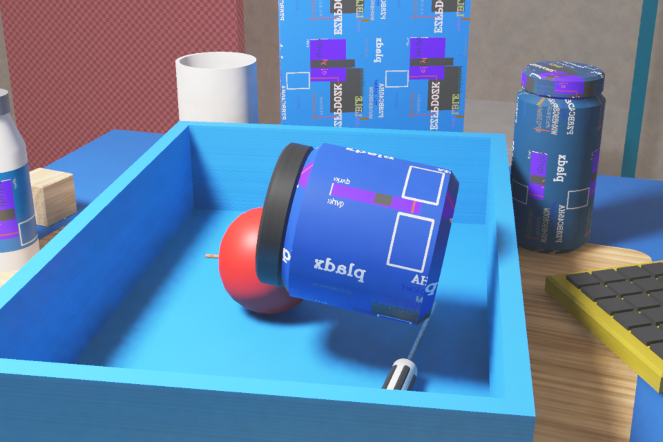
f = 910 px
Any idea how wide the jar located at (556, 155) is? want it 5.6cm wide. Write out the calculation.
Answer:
Distance from the camera ~ 65.8 cm
Edge pixels: (512, 154), (598, 161)
Size in the image = sqrt((598 - 512)**2 + (161 - 154)**2) = 86 px
Physical size = distance from the camera * size in the image / focal length = 65.8 * 86 / 910 = 6.2 cm
